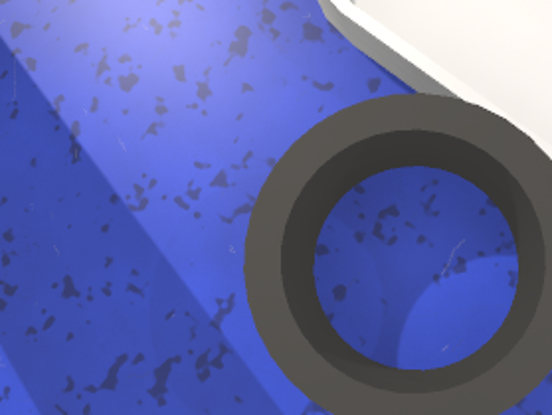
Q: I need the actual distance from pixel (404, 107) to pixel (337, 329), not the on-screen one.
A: About 9 cm
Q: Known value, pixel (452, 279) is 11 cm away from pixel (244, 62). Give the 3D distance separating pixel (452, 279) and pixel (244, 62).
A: 11 cm
